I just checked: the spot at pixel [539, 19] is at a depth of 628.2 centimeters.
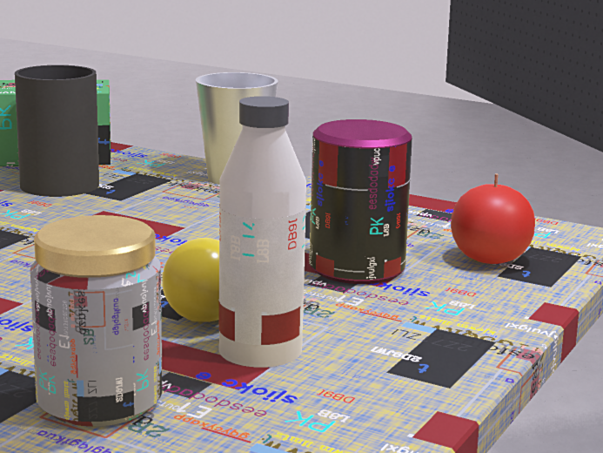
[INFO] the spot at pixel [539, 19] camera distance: 628.2 centimeters
